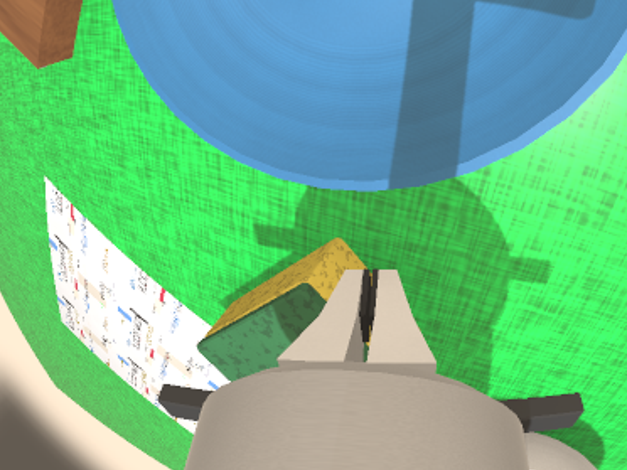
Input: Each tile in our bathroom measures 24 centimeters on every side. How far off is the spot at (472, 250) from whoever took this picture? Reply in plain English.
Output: It's 13.9 centimeters away.
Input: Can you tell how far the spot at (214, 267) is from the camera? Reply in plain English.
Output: 20.7 centimeters from the camera.
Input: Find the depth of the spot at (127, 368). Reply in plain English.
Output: 35.4 centimeters from the camera.
